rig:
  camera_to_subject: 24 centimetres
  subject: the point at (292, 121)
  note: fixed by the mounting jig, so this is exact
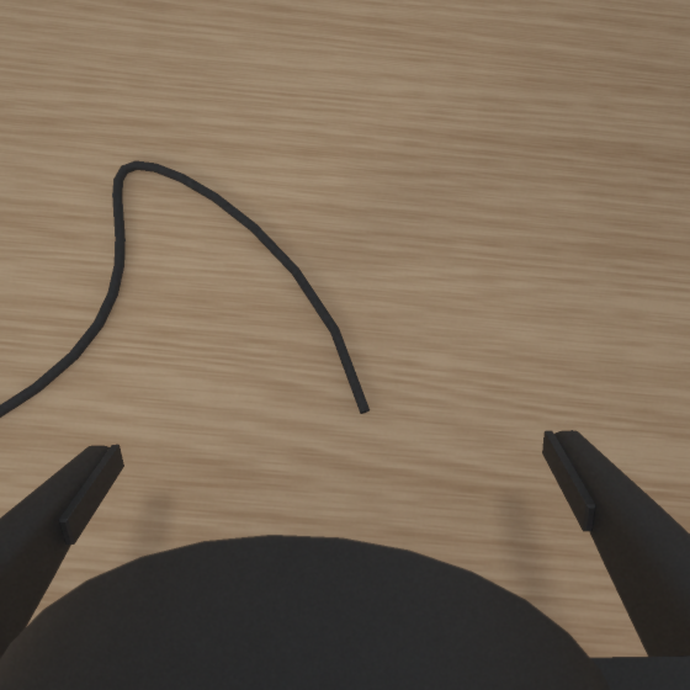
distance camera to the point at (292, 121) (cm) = 24
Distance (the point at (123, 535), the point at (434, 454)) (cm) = 10
